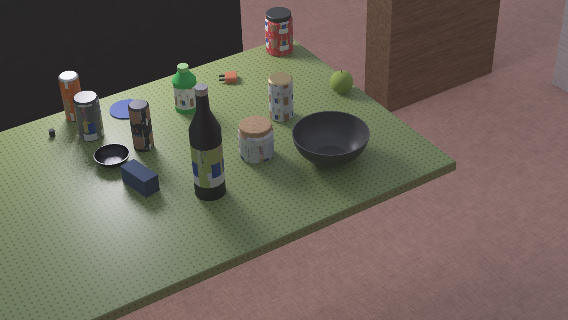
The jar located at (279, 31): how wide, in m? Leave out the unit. 0.08
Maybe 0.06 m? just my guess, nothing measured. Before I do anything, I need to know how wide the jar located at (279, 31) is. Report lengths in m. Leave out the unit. 0.08
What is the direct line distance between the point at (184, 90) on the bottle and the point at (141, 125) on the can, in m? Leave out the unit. 0.2
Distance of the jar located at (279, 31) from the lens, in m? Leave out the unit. 2.75
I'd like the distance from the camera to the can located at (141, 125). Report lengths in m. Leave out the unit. 2.38
